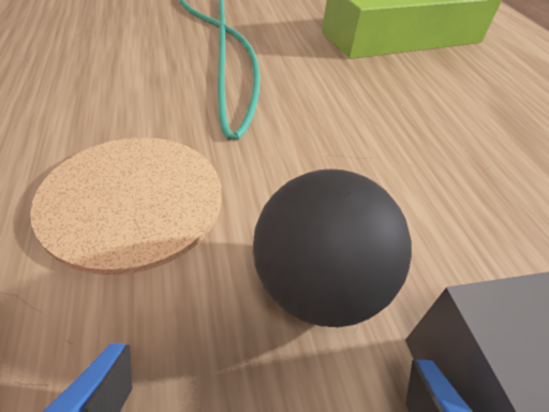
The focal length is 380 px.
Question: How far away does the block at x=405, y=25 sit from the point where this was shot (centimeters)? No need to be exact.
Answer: 30 cm.

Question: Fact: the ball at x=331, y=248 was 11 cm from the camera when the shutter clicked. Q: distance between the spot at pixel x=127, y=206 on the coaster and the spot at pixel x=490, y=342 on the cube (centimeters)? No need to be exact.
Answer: 15 cm.

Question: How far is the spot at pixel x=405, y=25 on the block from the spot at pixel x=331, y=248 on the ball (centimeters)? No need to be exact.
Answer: 25 cm.

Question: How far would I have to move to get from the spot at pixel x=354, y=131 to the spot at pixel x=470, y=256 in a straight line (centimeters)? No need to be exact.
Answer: 10 cm.

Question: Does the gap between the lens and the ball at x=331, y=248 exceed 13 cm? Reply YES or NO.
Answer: NO.

